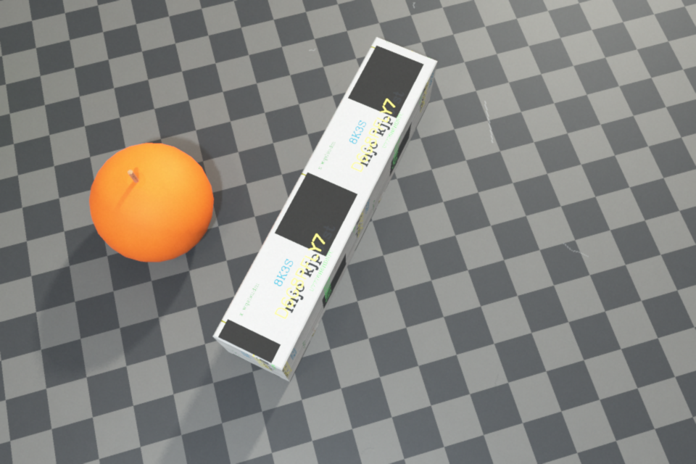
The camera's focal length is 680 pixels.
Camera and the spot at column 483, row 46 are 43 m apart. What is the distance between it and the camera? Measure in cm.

I think there's been a mix-up: it looks like 43.3 cm, not 43 m.

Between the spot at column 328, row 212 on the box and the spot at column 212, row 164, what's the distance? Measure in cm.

About 9.8 cm

